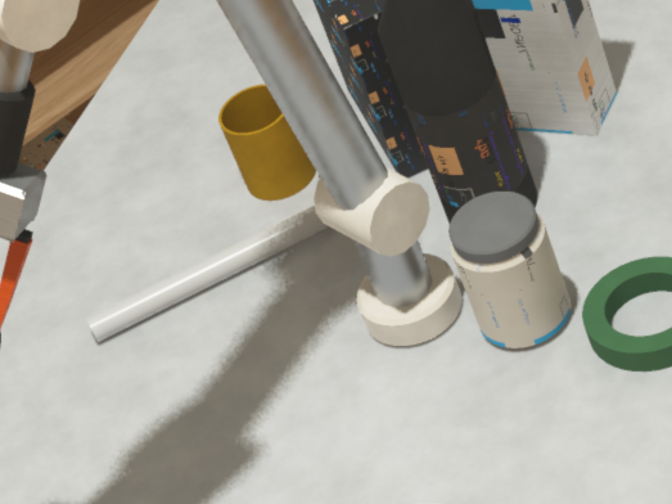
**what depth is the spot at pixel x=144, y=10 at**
roughly 3.66 m

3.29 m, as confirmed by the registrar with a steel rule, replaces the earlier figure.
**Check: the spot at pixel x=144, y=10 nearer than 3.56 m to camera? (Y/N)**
Y

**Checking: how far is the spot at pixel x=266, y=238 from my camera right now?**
roughly 2.27 m

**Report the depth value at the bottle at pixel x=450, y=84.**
roughly 2.11 m

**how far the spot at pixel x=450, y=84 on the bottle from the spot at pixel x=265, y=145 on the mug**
roughly 0.24 m

